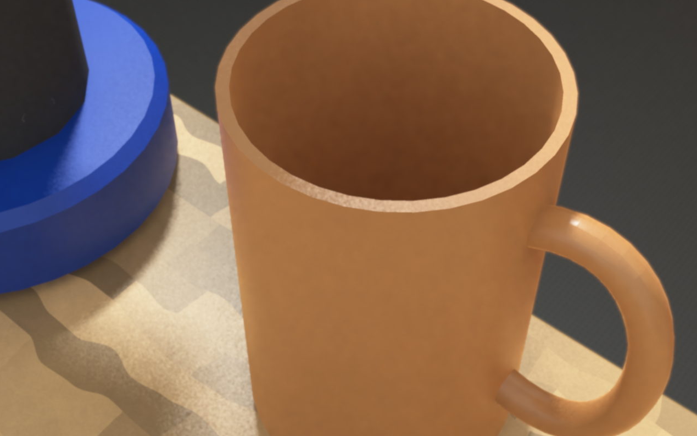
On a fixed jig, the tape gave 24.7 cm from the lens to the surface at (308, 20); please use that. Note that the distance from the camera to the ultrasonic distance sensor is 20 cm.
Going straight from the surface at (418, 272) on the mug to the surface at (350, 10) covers 7.5 cm.
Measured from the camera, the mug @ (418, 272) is 21 cm away.
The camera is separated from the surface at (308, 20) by 24.7 cm.
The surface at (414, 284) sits 21.2 cm from the camera.
